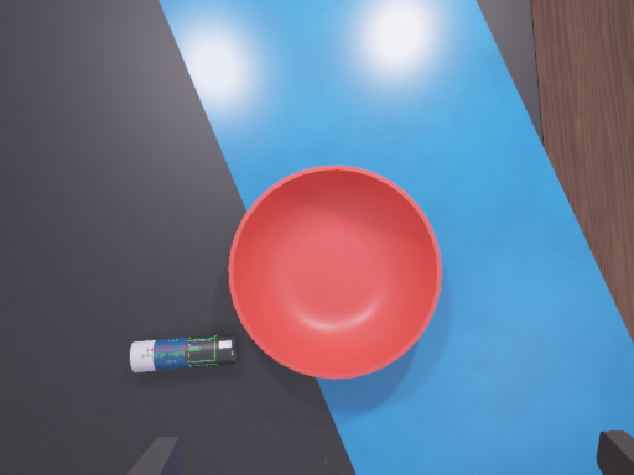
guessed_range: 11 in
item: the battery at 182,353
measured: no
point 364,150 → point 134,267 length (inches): 7.6
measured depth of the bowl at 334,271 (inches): 15.3
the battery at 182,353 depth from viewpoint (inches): 14.4
